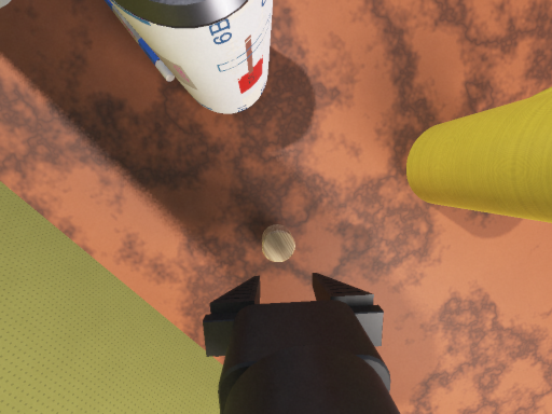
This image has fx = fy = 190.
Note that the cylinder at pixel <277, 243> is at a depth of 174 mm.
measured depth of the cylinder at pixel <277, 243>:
174 mm
